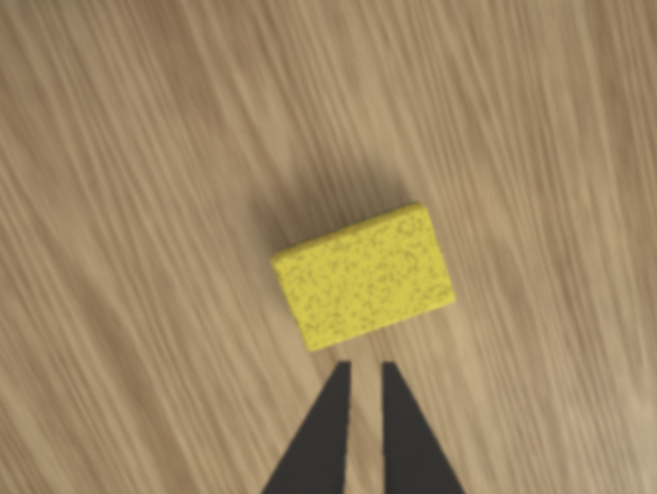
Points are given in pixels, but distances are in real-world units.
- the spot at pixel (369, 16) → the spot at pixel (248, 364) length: 0.21 metres.
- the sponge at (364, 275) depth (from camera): 0.234 metres.
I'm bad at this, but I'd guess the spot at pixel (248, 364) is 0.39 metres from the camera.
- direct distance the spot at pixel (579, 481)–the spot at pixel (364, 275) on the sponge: 0.211 metres.
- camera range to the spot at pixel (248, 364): 0.276 metres.
